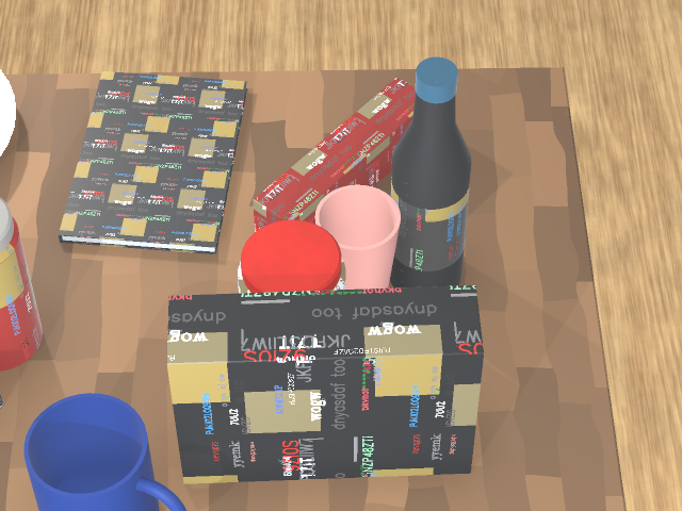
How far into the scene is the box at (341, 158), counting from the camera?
Approx. 4.6 ft

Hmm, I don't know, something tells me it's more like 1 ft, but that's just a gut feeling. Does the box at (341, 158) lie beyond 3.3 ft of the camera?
Yes

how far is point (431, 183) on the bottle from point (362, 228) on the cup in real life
Approx. 0.3 ft

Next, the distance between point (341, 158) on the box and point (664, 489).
Approx. 3.5 ft

